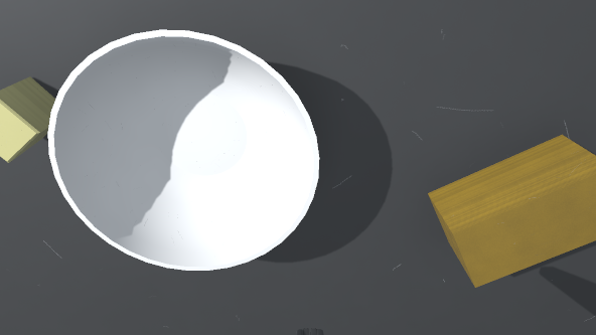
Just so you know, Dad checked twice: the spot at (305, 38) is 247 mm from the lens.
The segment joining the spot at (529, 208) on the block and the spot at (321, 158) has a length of 130 mm.
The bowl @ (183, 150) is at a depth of 272 mm.
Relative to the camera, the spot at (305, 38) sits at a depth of 247 mm.
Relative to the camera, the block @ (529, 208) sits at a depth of 246 mm.
